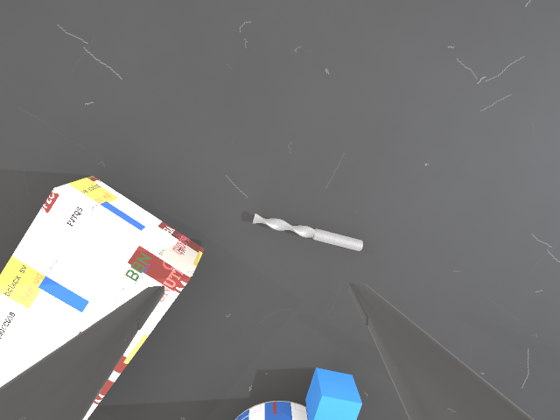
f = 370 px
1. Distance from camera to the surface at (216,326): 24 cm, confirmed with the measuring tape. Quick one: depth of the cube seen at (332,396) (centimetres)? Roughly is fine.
23 cm.
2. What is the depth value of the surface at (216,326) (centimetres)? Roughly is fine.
According to the information above, 24 cm.
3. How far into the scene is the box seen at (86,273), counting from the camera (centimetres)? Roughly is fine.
That's 18 cm.
